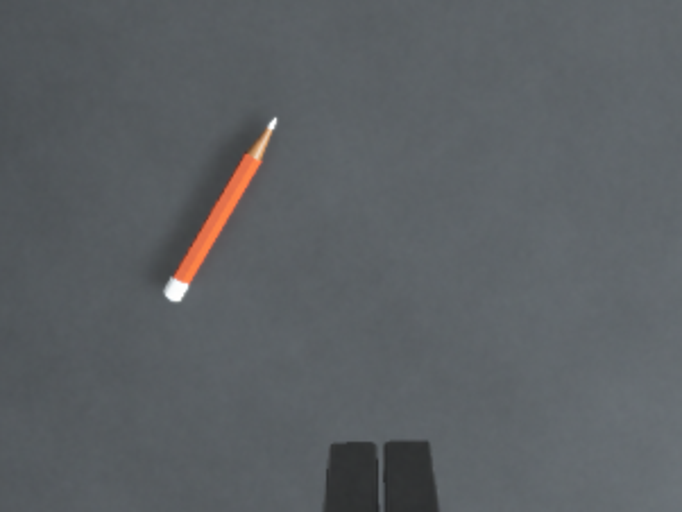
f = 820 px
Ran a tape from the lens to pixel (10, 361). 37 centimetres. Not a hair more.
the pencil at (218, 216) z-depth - 33.2 centimetres
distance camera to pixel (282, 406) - 34.1 centimetres
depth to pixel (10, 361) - 37 centimetres
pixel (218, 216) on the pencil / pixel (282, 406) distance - 8.2 centimetres
